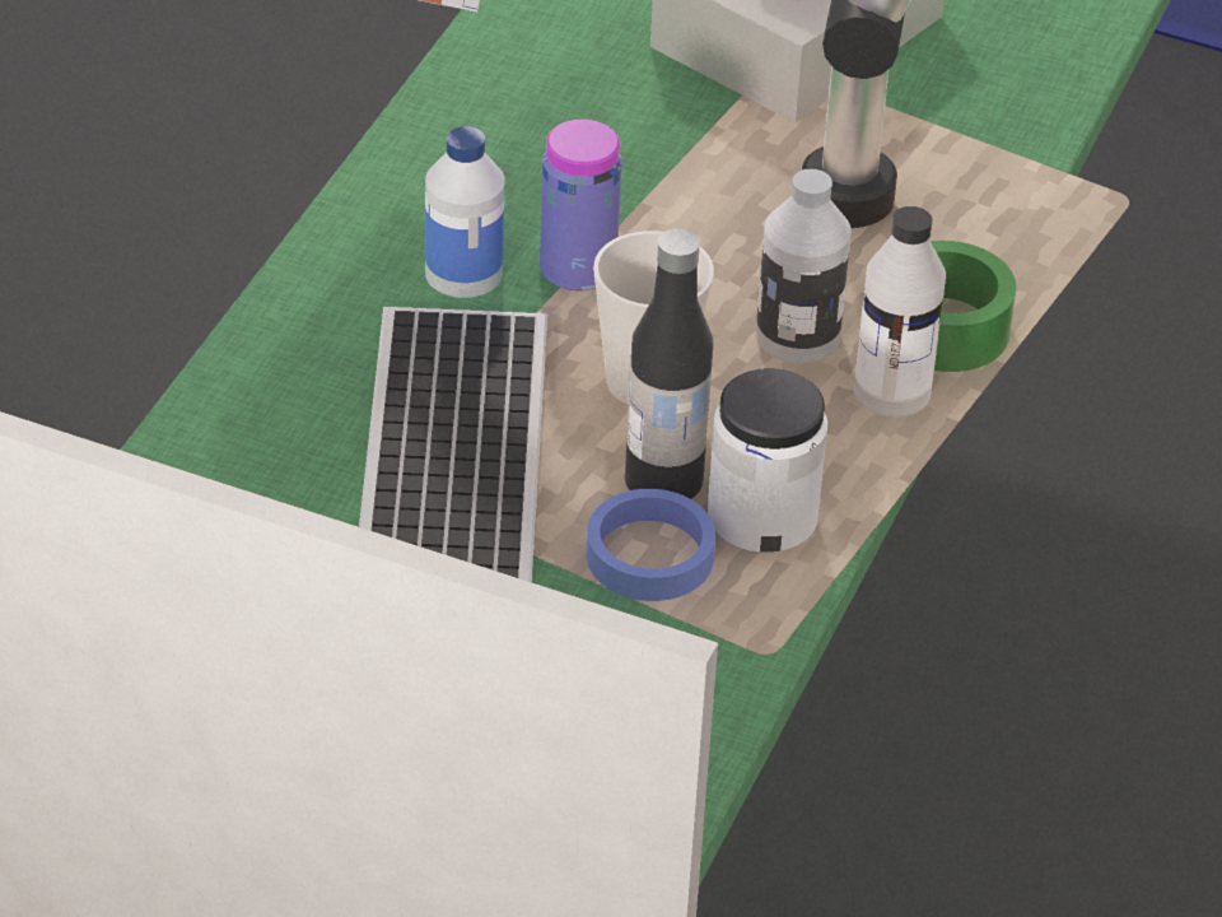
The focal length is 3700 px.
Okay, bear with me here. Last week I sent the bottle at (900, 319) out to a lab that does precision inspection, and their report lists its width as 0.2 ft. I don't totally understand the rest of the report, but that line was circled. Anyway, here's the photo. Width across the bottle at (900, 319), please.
0.2 ft
